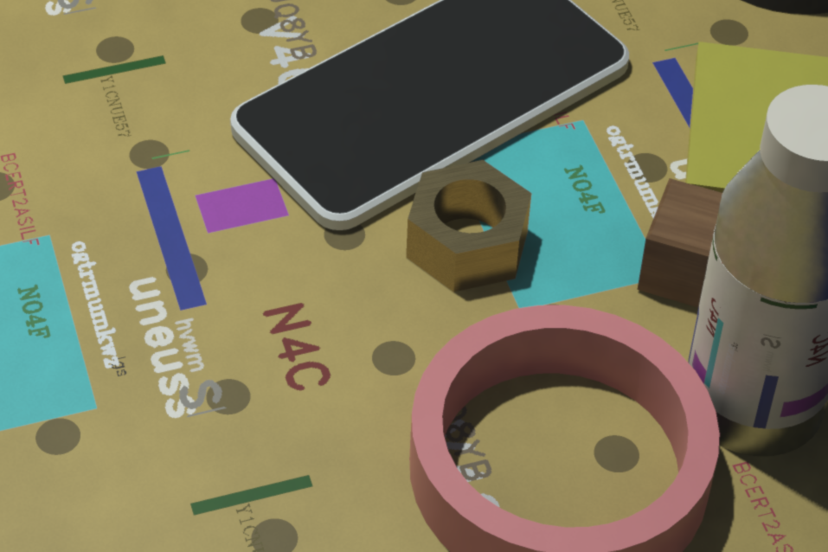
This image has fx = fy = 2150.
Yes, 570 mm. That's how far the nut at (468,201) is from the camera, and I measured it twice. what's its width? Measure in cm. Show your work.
Distance from the camera = 57.0 cm (as stated)
Edge pixels: (410, 211), (524, 240)
Apparent span = sqrt((524 - 410)^2 + (240 - 211)^2) = 118 px
Physical span = distance from the camera * apparent span / focal length = 57.0 * 118 / 2150 = 3.1 cm
